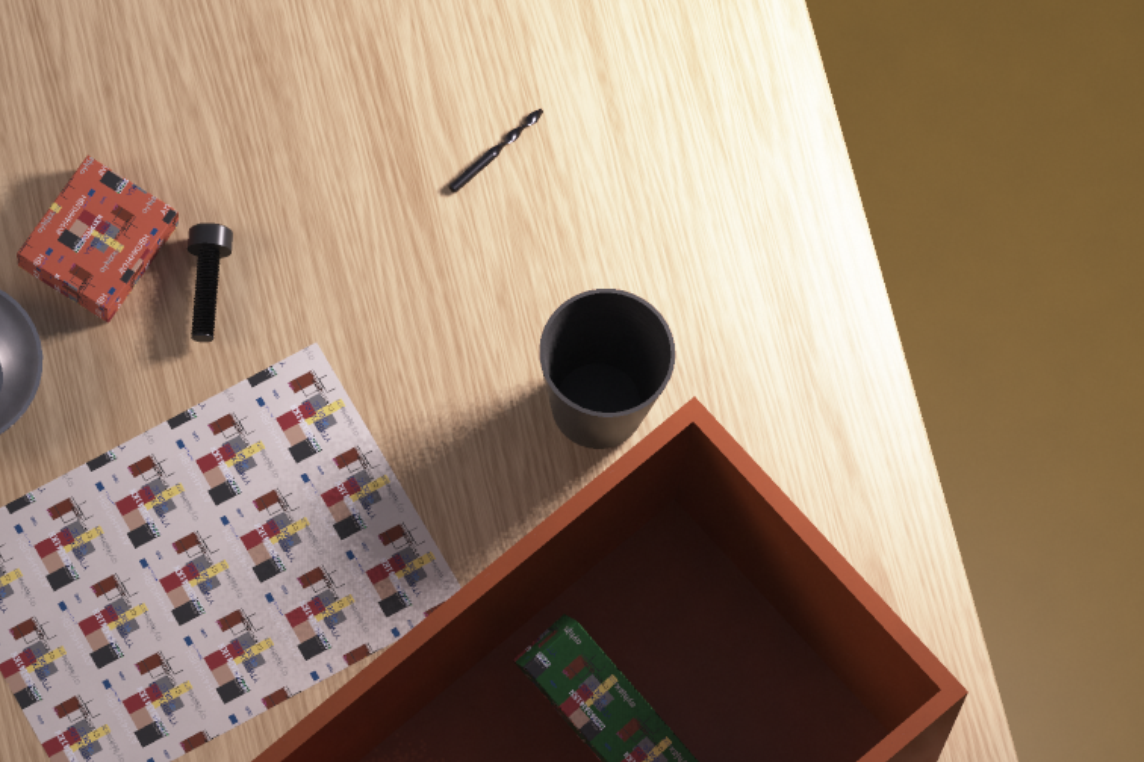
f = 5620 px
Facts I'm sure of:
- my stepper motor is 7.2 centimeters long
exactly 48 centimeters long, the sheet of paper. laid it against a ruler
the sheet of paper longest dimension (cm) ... 48
